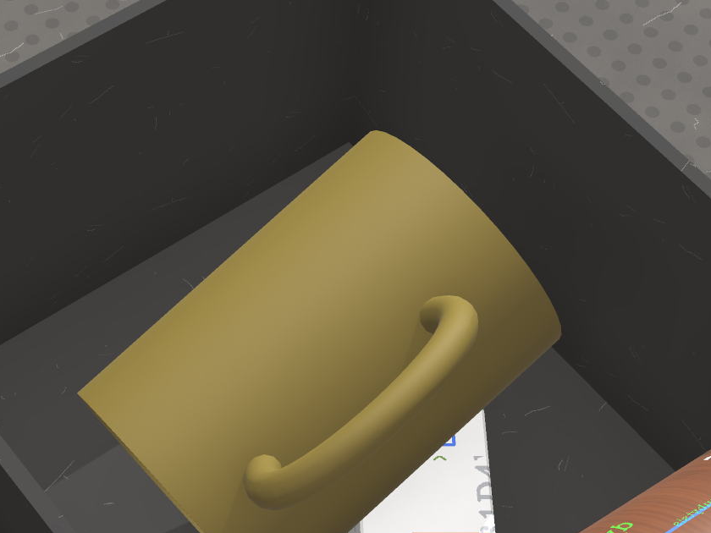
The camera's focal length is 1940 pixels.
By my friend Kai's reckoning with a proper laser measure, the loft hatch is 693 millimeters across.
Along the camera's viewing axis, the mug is 505 millimeters out.
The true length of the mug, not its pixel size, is 111 millimeters.
